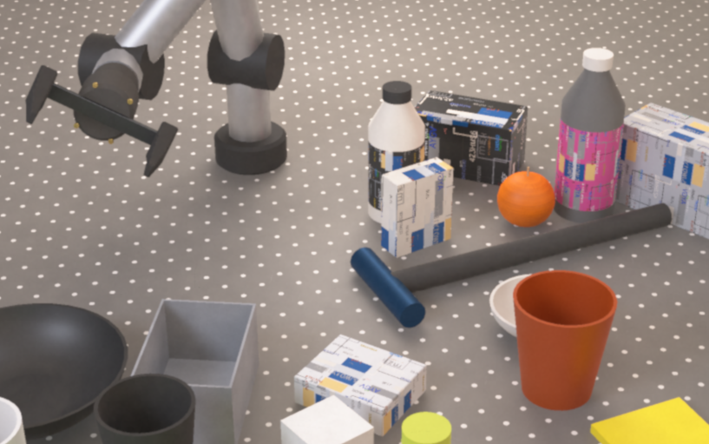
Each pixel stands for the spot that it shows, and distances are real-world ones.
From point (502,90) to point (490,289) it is 47 cm.
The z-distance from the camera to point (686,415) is 108 cm.
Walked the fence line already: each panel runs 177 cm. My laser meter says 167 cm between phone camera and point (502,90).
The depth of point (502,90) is 167 cm.
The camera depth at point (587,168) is 134 cm.
